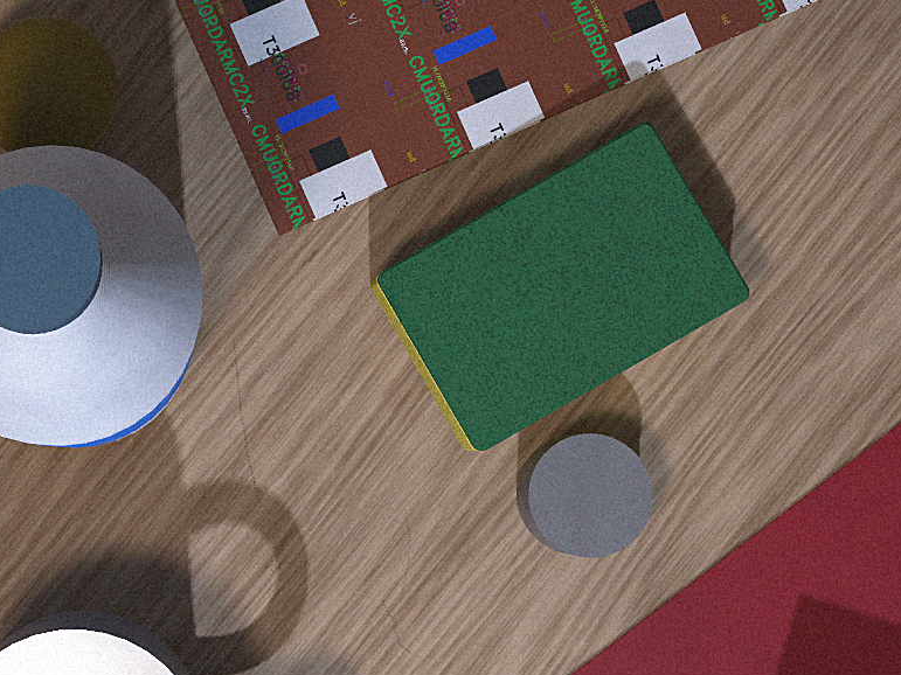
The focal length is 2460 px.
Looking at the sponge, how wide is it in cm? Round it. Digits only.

6

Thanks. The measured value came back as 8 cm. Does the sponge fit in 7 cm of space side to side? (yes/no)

no

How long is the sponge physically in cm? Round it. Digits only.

13

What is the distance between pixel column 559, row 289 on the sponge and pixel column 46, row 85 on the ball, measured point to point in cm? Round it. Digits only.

21

